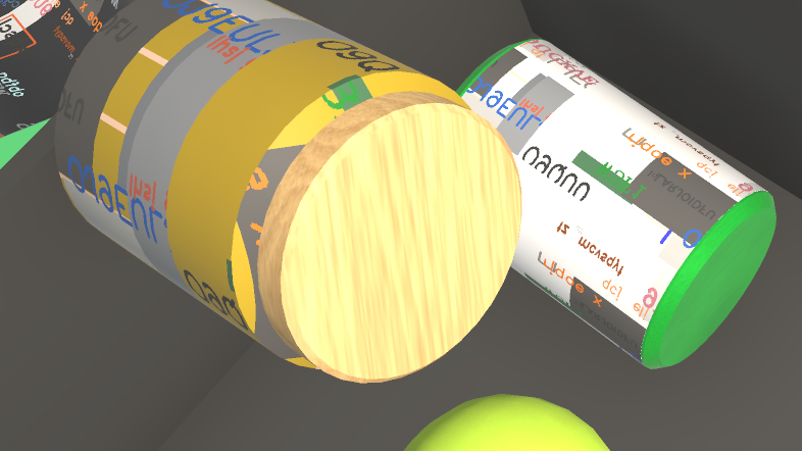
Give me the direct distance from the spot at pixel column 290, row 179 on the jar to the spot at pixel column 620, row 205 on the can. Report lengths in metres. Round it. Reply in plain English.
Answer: The segment joining the spot at pixel column 290, row 179 on the jar and the spot at pixel column 620, row 205 on the can has a length of 0.17 m.
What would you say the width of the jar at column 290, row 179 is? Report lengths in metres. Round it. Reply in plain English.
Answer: The width of the jar at column 290, row 179 is 0.08 m.
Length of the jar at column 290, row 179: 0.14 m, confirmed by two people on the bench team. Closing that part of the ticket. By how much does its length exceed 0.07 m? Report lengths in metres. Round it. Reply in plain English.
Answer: Going by the figure you gave, it's 0.07 m.
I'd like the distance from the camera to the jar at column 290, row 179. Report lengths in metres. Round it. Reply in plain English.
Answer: Measured from the camera, the jar at column 290, row 179 is 0.47 m away.
